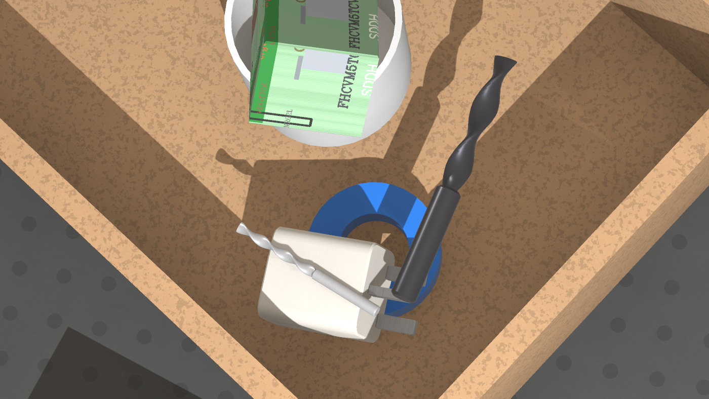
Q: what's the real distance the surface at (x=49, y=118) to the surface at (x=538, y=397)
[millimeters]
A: 263
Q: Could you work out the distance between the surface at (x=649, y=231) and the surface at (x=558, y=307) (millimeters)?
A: 76
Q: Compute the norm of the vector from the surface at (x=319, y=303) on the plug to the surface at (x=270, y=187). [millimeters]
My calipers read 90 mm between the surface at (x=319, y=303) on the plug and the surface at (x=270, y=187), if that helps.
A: 90
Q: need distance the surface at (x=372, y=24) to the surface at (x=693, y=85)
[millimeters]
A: 230
